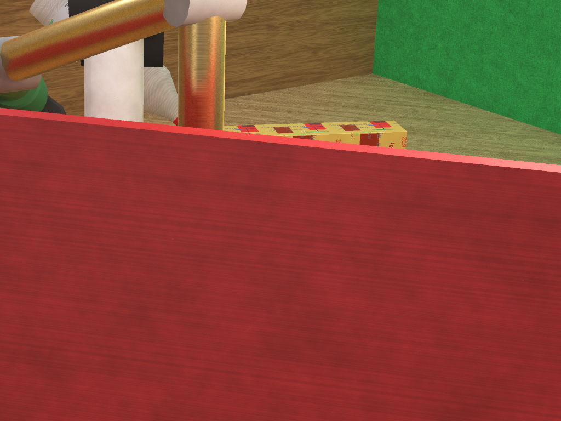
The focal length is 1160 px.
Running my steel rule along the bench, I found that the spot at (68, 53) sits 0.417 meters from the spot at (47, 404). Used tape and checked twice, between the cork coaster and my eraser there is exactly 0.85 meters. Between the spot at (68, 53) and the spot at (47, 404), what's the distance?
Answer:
It comes to 0.417 meters.
